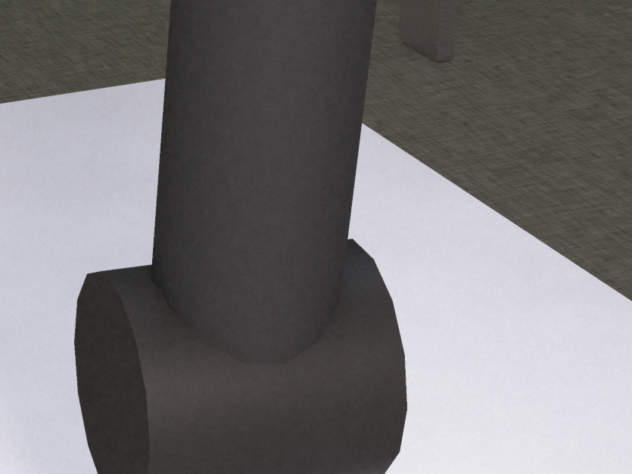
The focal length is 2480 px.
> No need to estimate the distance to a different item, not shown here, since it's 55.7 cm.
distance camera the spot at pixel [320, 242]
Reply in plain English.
61.7 cm or so.
